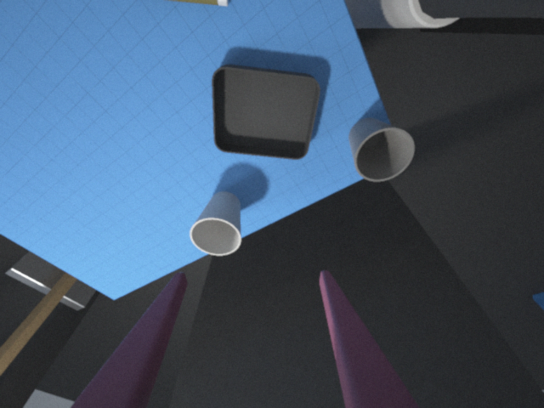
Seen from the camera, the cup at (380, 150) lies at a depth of 40.4 centimeters.
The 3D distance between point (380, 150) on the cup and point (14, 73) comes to 57.6 centimeters.
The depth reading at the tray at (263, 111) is 39 centimeters.
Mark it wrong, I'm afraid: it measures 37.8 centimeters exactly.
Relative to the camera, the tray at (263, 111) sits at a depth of 37.8 centimeters.
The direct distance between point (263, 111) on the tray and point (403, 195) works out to 113.3 centimeters.
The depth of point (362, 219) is 78.8 centimeters.
